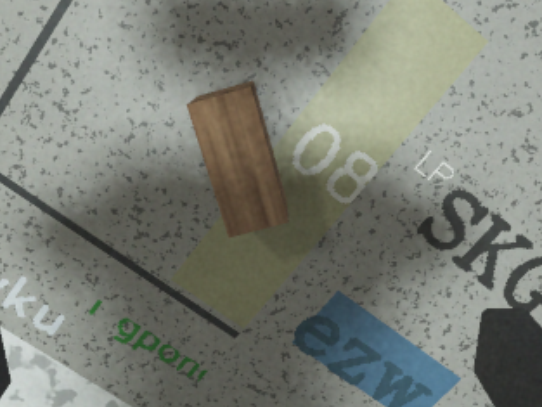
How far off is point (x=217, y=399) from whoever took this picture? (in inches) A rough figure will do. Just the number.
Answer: 8
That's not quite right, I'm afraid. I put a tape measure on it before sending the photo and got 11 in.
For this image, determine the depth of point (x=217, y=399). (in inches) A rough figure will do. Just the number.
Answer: 11
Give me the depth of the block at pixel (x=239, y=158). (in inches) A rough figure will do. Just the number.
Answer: 8
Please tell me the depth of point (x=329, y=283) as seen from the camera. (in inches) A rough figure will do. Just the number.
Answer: 10
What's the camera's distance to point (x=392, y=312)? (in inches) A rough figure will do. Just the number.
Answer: 10
